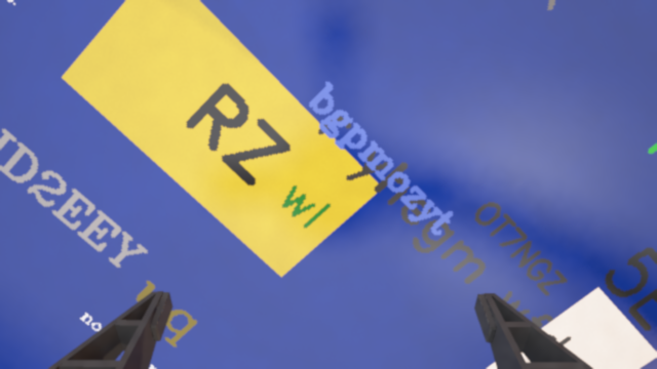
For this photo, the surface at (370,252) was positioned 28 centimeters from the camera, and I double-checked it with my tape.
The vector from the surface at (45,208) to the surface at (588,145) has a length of 31.1 centimeters.
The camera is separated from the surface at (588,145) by 25.9 centimeters.
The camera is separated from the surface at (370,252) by 28 centimeters.
